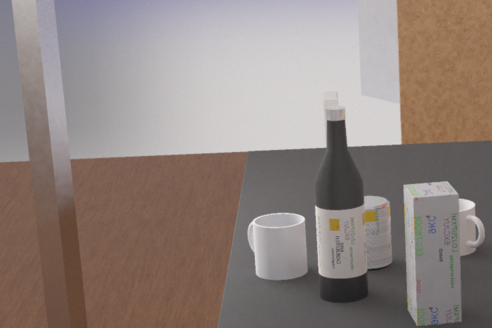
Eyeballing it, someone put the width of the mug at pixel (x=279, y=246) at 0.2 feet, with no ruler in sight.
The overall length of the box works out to 0.7 feet.
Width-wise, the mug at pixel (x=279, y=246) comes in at 0.3 feet.
